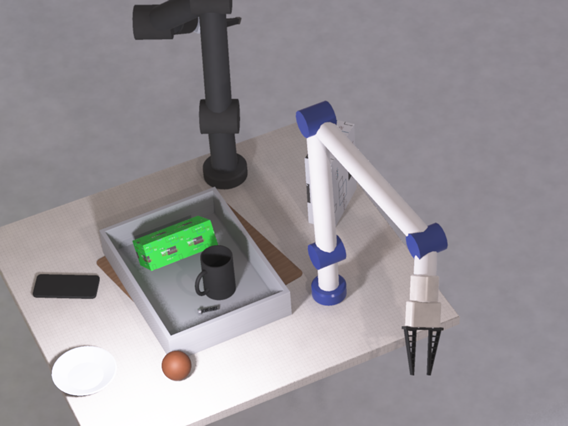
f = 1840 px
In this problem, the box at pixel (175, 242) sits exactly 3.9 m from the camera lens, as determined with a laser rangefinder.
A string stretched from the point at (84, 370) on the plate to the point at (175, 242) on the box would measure 0.34 m.
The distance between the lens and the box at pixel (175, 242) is 3.9 m.
